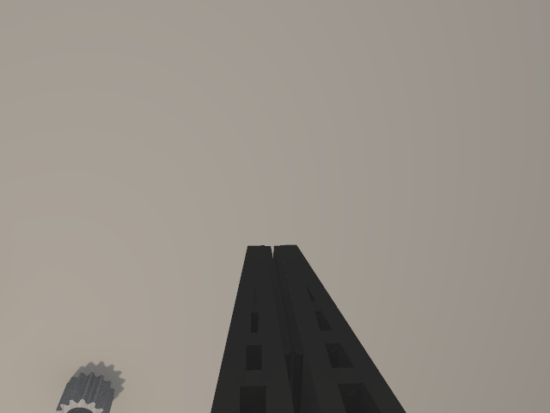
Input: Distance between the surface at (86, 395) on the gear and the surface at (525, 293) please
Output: 0.267 m
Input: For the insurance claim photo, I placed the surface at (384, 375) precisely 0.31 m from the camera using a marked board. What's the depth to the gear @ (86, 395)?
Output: 0.27 m
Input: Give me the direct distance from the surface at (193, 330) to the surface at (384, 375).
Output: 0.124 m
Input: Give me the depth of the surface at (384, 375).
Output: 0.31 m
